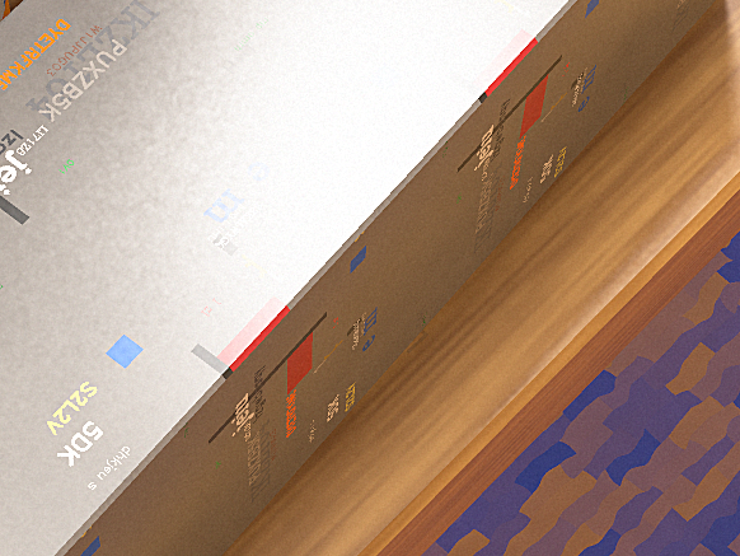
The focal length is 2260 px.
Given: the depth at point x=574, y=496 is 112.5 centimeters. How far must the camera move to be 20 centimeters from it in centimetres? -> Going by the figure you gave, it's 92.5 centimeters.
